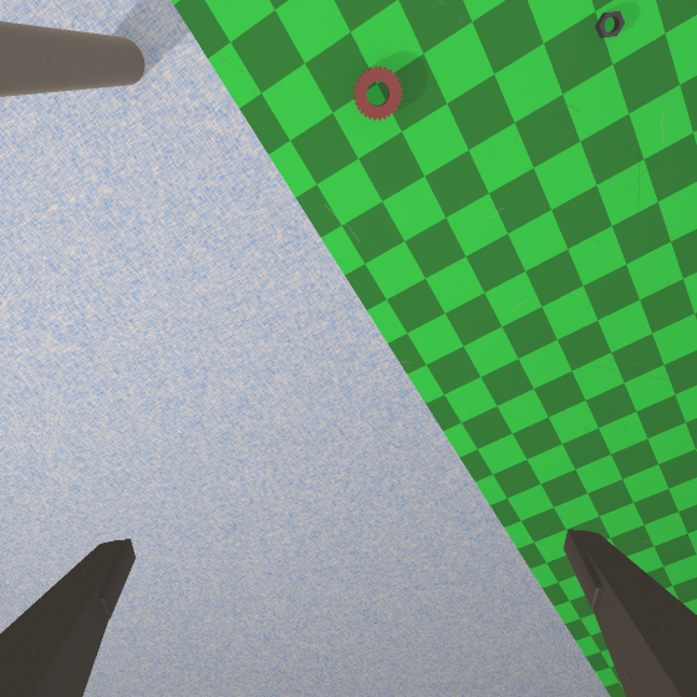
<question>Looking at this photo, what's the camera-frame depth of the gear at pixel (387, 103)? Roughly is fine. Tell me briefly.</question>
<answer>I'd say 33 centimetres.</answer>
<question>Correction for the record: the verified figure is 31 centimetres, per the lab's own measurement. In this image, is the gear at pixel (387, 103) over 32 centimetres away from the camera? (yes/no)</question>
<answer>No</answer>
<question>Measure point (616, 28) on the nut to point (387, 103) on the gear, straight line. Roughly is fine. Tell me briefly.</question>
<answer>It comes to 13 centimetres.</answer>
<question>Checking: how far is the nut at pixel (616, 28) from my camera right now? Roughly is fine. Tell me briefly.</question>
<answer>It's 30 centimetres away.</answer>
